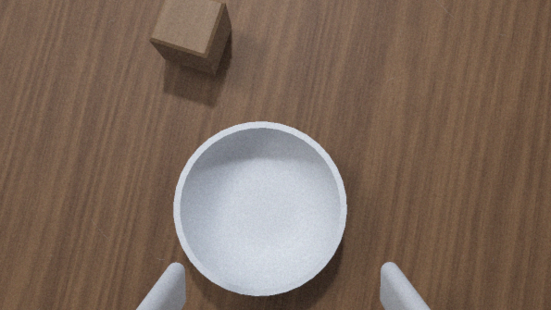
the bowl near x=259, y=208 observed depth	20 centimetres
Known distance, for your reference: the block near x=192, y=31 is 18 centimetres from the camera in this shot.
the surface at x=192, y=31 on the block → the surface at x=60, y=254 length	13 centimetres
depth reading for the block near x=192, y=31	18 centimetres
